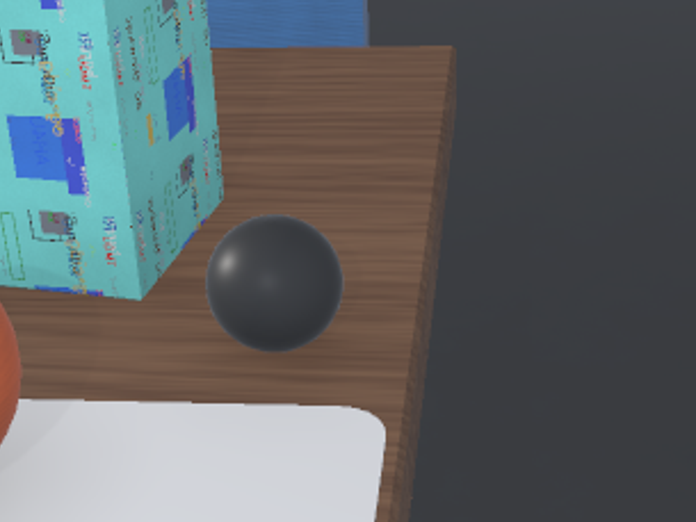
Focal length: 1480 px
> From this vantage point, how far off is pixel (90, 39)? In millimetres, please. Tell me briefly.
Its depth is about 426 mm.
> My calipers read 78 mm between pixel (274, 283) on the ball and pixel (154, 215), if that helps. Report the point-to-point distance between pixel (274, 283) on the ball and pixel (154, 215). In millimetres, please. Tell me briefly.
Straight line: 78 mm.
